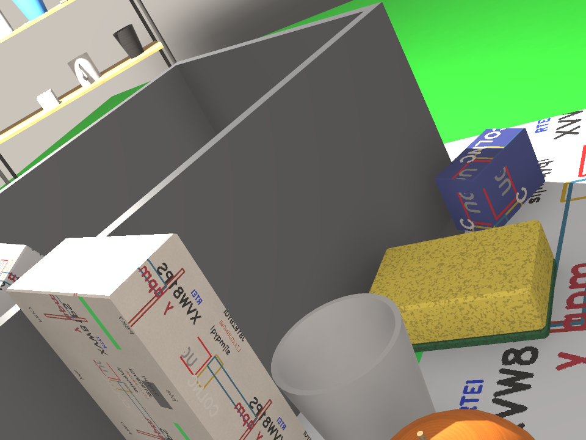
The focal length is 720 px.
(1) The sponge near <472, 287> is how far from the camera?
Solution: The sponge near <472, 287> sits about 41.2 cm away.
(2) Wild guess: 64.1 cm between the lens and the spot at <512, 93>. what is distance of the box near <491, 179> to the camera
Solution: The box near <491, 179> sits about 50.2 cm away.
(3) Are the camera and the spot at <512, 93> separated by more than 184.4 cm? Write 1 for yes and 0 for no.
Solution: 1
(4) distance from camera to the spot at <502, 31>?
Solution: Its depth is about 313.2 cm.
